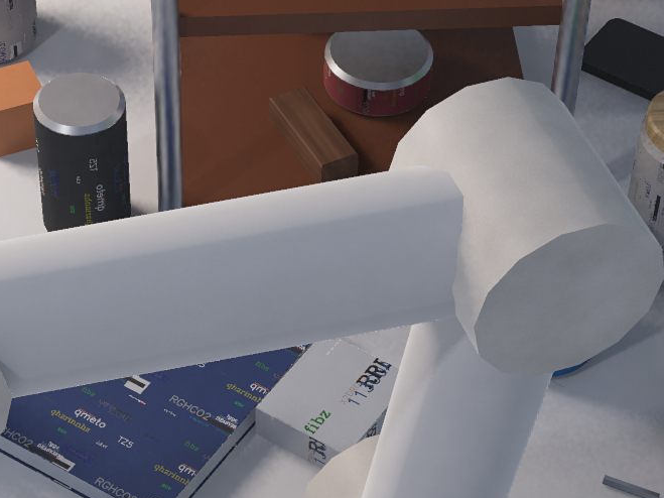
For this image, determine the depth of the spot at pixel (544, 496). around 1489 mm
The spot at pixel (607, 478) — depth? around 1495 mm
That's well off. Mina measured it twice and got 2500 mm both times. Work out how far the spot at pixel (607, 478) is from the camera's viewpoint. 2500 mm
